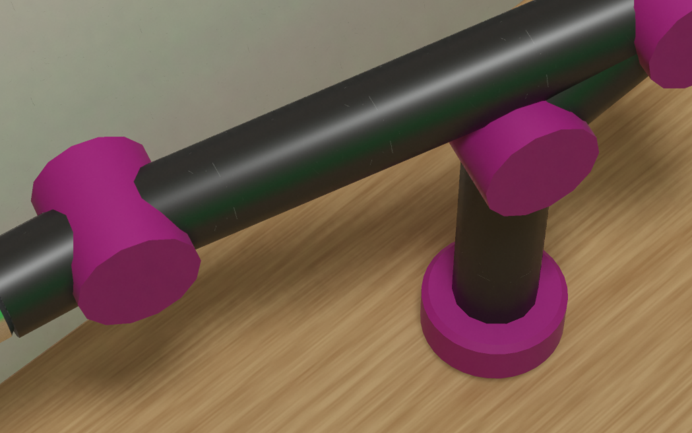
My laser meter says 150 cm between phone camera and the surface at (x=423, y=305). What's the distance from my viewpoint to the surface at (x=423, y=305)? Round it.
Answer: 150 cm
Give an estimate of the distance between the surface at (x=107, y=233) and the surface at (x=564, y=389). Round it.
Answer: 41 cm
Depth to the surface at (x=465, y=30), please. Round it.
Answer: 130 cm
